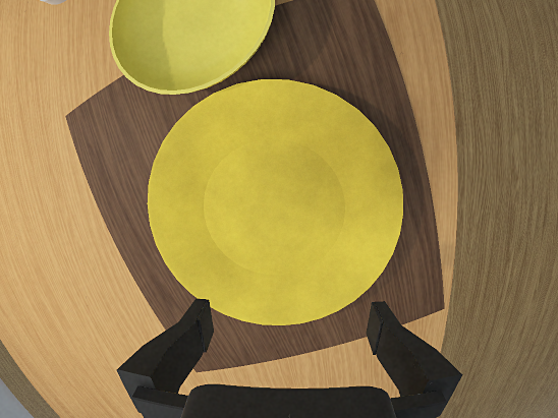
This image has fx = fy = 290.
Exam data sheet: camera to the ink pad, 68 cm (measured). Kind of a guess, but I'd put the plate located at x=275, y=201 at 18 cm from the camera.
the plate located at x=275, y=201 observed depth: 24.9 cm
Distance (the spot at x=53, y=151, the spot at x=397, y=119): 36.1 cm
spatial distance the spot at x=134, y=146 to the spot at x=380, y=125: 22.4 cm
